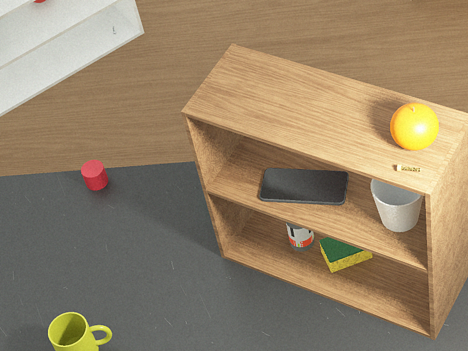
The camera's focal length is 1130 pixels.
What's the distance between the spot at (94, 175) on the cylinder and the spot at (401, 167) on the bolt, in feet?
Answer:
In the real scene, the spot at (94, 175) on the cylinder and the spot at (401, 167) on the bolt are separated by 2.7ft, point to point.
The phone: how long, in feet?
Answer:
The overall length of the phone works out to 0.5ft.
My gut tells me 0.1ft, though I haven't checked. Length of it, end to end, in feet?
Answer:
The true length of the phone, not its pixel size, is 0.5ft.
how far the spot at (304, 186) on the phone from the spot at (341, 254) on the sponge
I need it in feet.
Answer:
A string stretched from the spot at (304, 186) on the phone to the spot at (341, 254) on the sponge would measure 0.6ft.
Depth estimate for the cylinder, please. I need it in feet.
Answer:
The cylinder sits 7.9ft from the camera.
